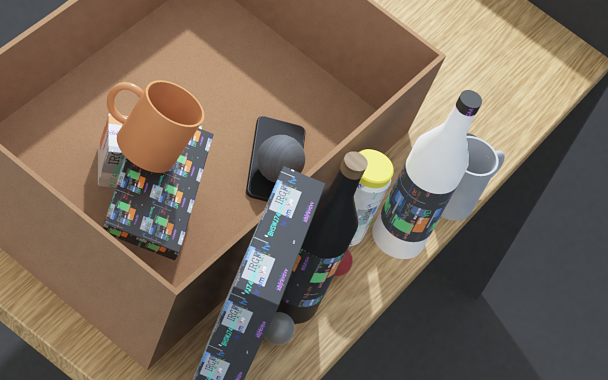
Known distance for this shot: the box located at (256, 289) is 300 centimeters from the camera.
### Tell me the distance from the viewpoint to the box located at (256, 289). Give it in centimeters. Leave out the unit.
300

